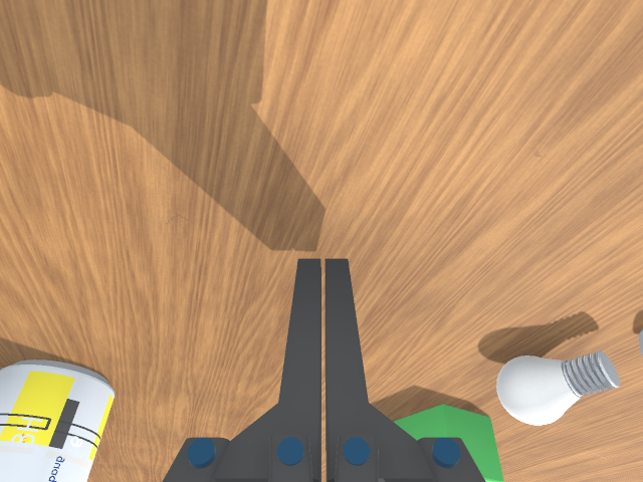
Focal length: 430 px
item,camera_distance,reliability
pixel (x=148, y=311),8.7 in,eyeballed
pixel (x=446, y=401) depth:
9 in
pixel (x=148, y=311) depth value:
6.4 in
